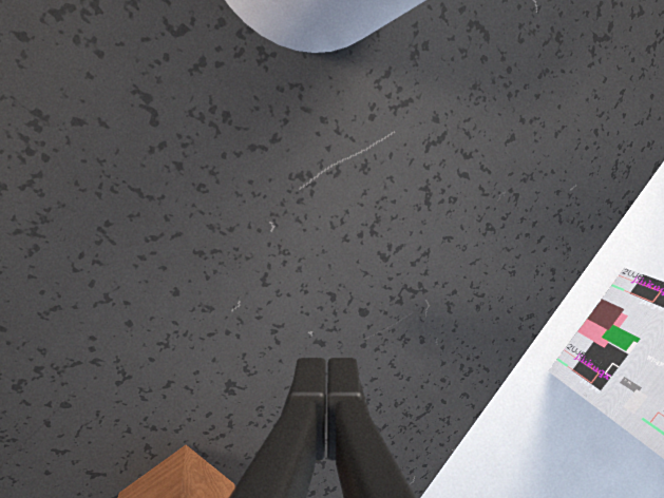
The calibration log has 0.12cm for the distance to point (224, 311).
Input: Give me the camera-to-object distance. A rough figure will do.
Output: 0.12cm can't be right. It looks like about 17cm.
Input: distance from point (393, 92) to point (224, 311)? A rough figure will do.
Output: 12cm
